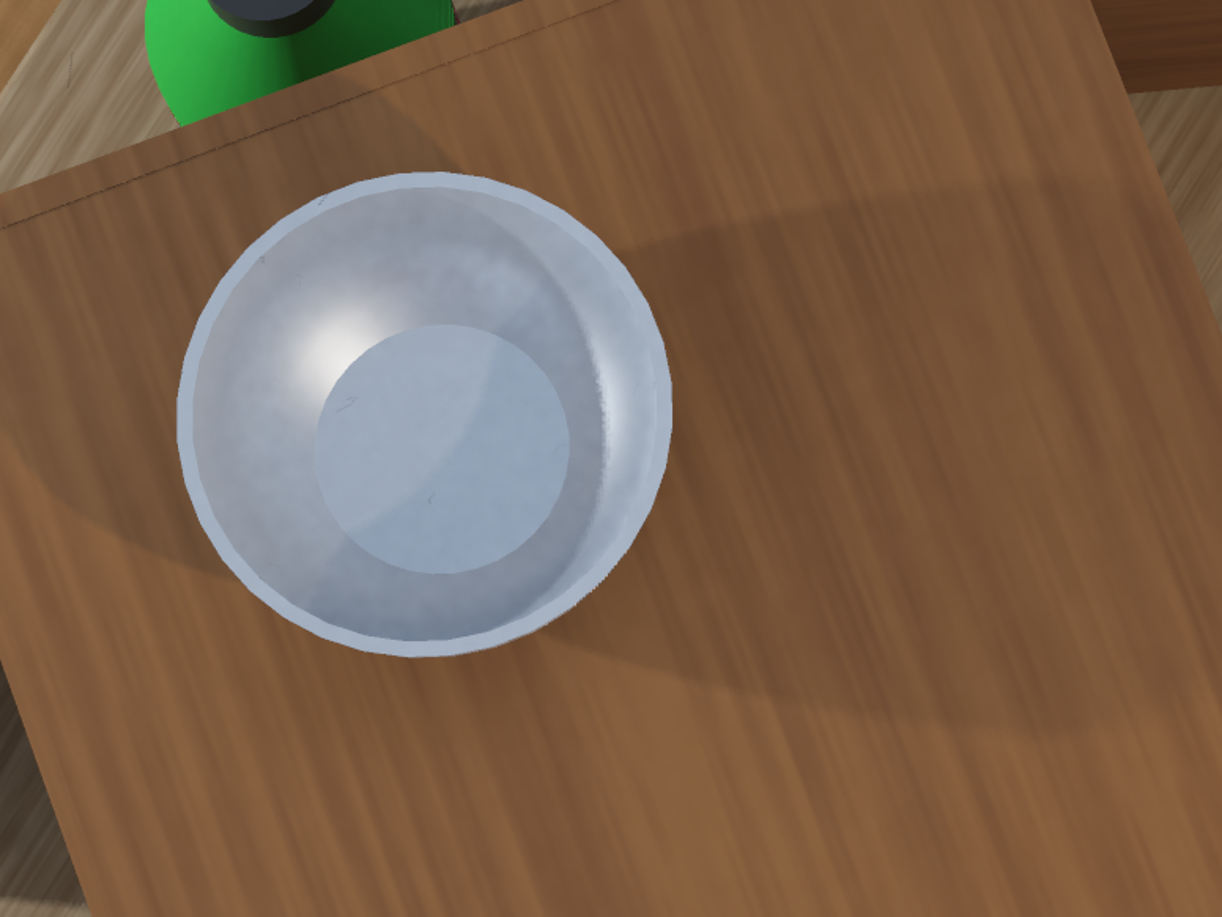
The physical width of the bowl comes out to 10 cm.
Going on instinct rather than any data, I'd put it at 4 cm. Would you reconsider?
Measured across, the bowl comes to 10 cm.
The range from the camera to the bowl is 150 cm.
